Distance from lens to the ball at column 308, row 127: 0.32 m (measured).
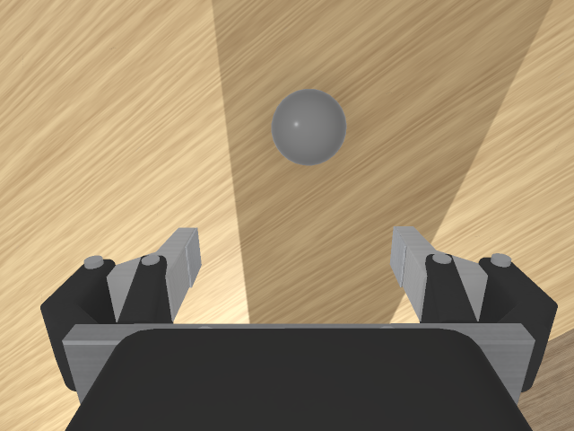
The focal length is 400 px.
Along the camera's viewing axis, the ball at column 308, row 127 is 0.32 m out.
